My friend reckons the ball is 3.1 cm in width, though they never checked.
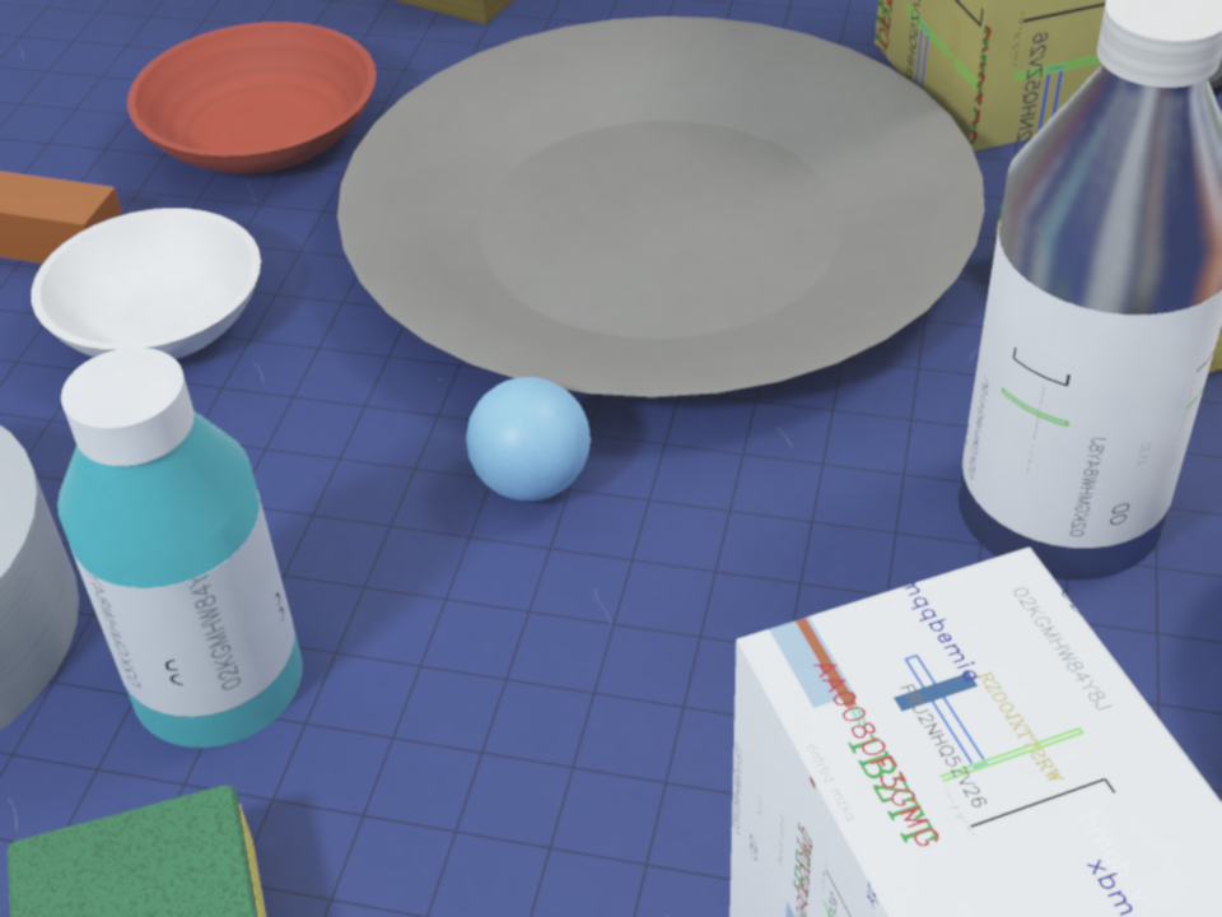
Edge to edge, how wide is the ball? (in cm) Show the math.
Distance ≈ 52.9 cm
Endpoints: (466, 438), (588, 438)
Size in the image = 588 − 466 = 122 px
Focal length ≈ 1670 px
True size = distance × size in the image / focal length = 52.9 × 122 / 1670 = 3.9 cm
